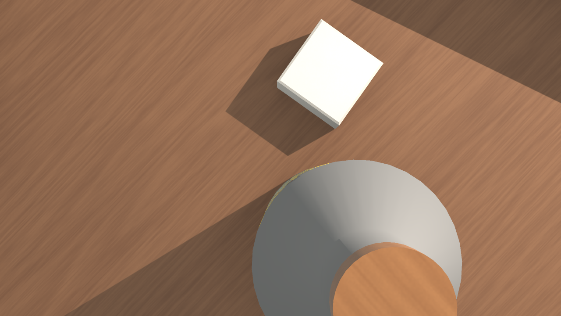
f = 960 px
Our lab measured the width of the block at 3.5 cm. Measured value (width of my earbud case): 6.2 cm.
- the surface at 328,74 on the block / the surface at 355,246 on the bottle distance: 21.6 cm
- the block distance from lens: 44.1 cm
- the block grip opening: 3.5 cm
